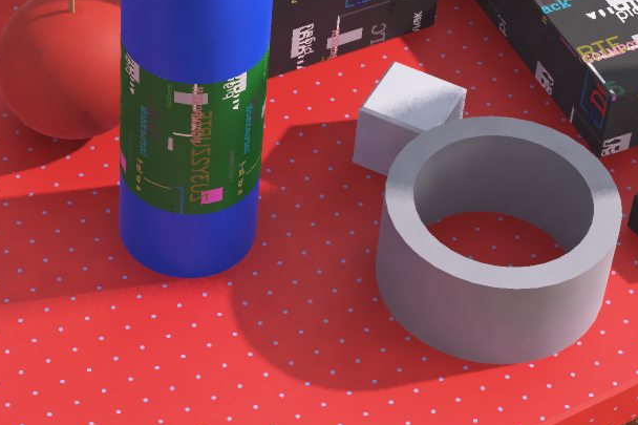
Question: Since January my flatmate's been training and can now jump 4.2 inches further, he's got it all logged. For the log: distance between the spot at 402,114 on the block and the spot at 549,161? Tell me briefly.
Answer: That's roughly 3 inches.

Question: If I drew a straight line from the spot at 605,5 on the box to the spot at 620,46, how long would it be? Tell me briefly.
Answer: Around 1 inch.

